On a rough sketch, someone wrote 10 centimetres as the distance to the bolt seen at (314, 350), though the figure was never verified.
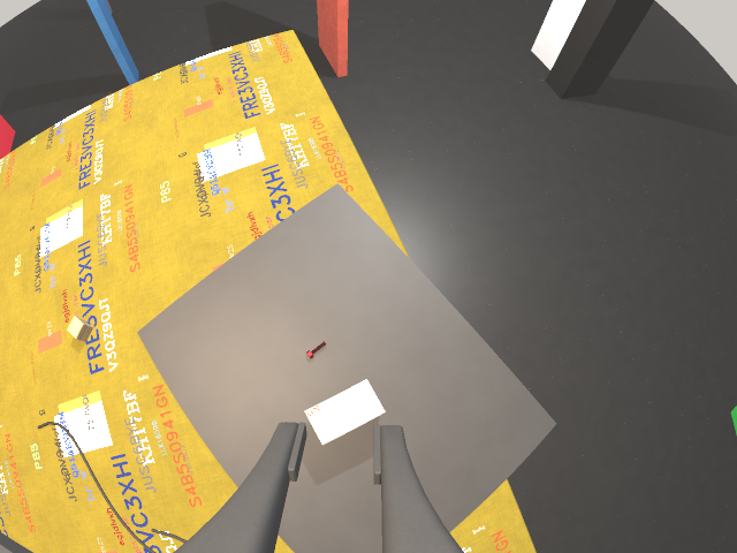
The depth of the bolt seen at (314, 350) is 47.3 centimetres.
